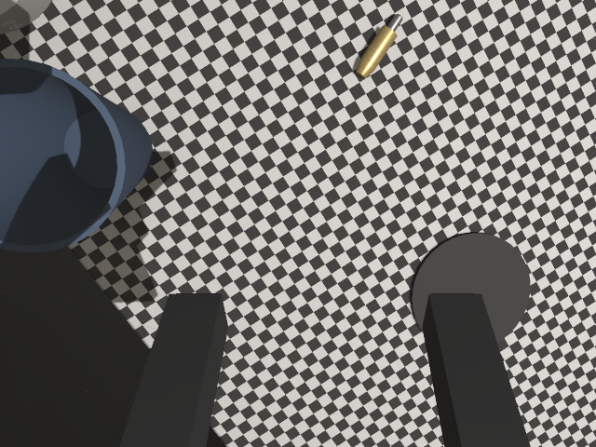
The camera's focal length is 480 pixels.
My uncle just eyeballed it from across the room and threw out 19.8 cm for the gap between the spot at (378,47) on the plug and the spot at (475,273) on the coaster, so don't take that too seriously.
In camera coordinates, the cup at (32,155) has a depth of 25.8 cm.
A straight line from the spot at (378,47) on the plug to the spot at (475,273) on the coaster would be 16.3 cm long.
